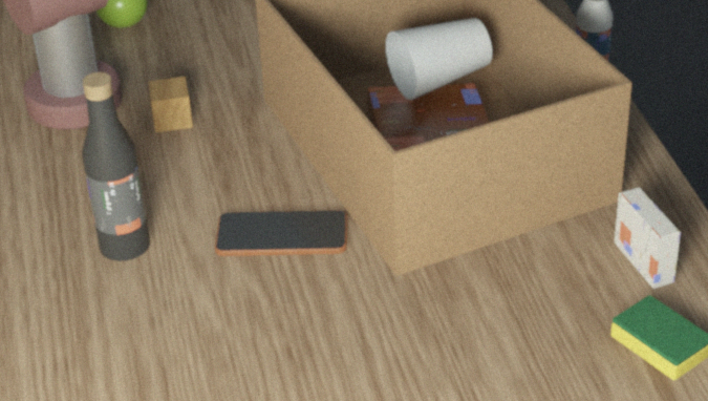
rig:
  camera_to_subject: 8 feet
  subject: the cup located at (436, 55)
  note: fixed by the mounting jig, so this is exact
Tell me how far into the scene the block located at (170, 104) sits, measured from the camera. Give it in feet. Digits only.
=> 8
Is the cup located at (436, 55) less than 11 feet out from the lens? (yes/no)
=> yes
